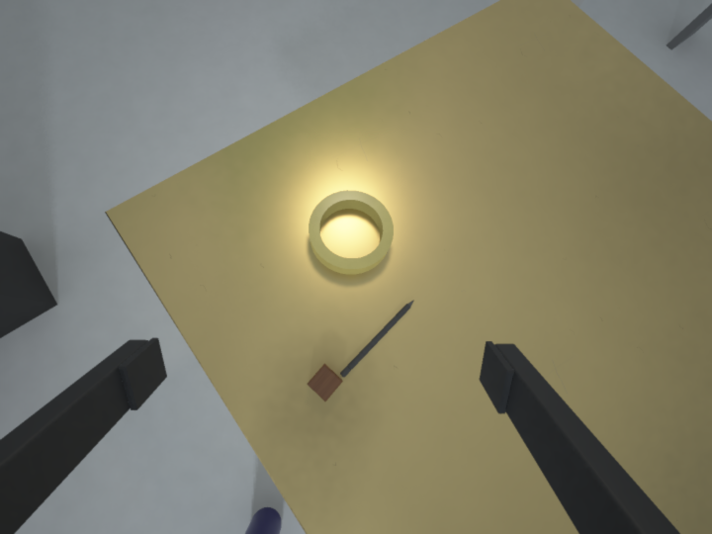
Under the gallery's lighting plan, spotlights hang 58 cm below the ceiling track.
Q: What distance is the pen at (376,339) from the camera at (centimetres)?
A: 34.3 centimetres
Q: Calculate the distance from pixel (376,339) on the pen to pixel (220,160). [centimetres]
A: 30.6 centimetres
